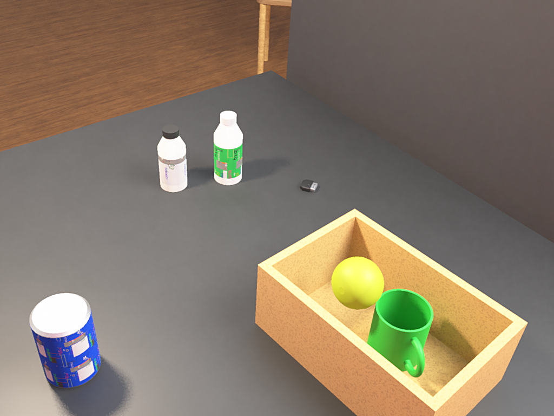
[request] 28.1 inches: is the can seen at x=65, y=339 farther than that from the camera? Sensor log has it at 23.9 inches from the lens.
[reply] no
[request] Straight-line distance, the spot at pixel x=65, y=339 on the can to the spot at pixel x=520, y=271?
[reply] approximately 23.6 inches
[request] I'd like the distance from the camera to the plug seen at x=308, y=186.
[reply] approximately 37.7 inches
